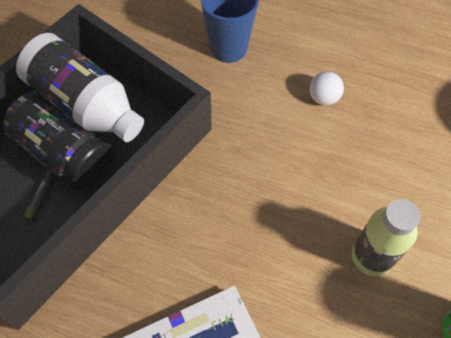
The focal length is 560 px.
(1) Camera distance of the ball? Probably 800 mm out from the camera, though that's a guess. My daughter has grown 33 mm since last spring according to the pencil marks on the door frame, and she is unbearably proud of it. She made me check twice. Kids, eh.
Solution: 654 mm.
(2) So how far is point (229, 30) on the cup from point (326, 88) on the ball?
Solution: 131 mm.
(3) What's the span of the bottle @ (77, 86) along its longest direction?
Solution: 145 mm.
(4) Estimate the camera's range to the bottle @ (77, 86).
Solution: 565 mm.
